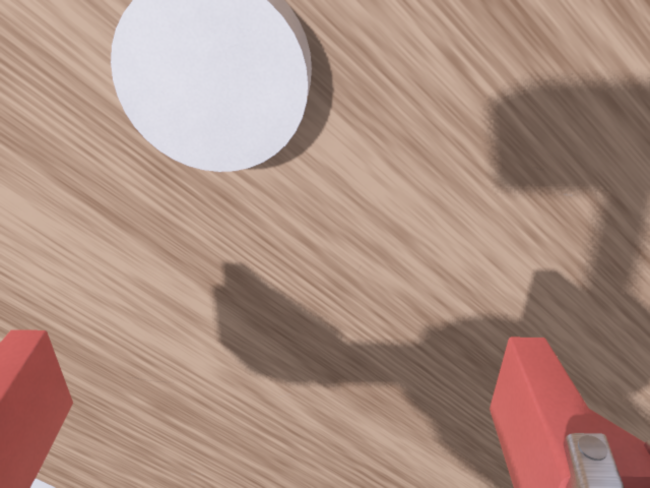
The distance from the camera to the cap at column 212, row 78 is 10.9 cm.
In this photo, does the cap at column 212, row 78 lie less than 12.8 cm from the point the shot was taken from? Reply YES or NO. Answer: YES.
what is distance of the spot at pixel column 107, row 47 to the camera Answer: Approx. 11.8 cm.
